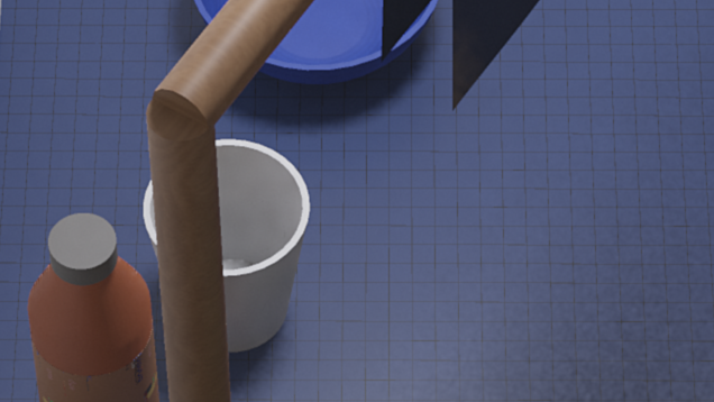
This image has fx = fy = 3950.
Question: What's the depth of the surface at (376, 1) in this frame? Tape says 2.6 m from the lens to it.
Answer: 2.6 m

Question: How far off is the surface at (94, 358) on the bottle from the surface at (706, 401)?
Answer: Approx. 0.4 m

